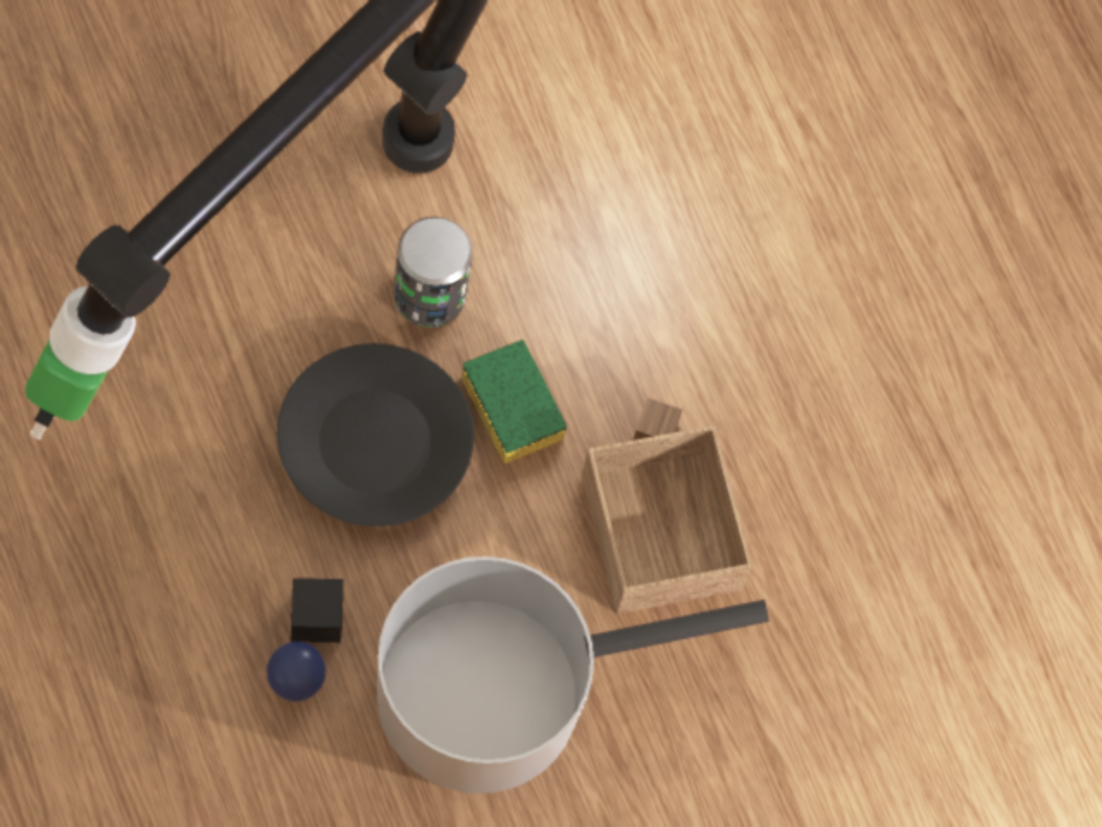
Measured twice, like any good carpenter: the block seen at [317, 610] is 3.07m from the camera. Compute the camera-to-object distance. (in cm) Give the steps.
Distance ≈ 307.0 cm (as stated)
No estimate is needed, so the answer is 307.0 cm.
